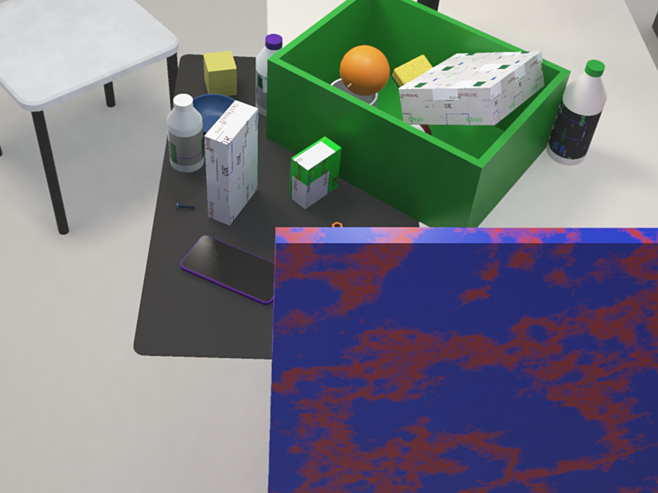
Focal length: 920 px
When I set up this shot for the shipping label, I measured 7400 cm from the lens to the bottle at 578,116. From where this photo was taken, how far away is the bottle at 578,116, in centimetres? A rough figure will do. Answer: About 154 cm, going by the photo. Is 7400 cm a typo?
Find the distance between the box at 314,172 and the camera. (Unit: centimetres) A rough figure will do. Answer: Roughly 146 cm.
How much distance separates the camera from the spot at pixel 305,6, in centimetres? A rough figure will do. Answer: Roughly 189 cm from the viewpoint.
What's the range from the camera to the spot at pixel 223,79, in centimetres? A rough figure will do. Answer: Estimated at 165 cm.
